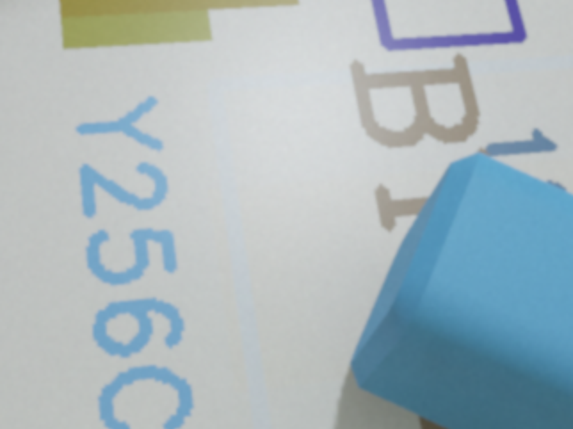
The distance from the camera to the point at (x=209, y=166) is 15.7 centimeters.
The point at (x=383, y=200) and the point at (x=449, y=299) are 4.9 centimeters apart.
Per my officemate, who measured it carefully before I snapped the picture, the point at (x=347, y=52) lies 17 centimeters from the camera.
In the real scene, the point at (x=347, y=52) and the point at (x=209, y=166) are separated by 3.4 centimeters, point to point.
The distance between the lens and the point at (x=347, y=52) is 17 centimeters.
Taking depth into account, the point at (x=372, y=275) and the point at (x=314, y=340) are 1.5 centimeters apart.
